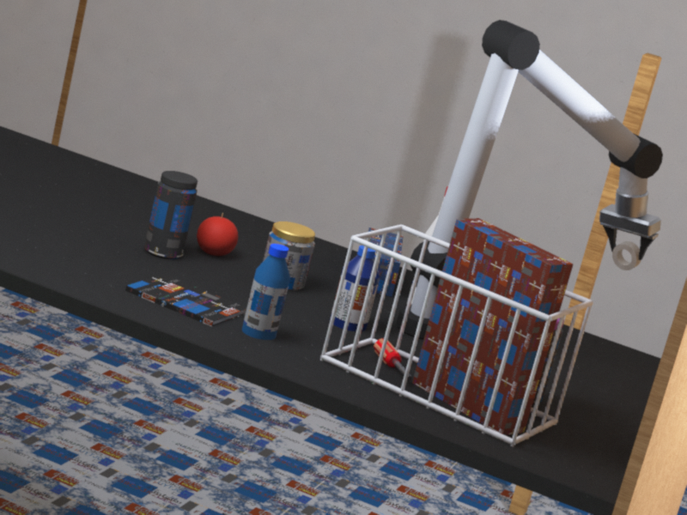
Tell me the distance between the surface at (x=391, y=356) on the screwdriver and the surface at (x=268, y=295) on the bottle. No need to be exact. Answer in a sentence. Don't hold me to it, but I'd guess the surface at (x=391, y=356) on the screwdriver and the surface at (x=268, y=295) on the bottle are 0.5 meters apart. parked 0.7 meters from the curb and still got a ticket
The distance is about 0.2 meters.
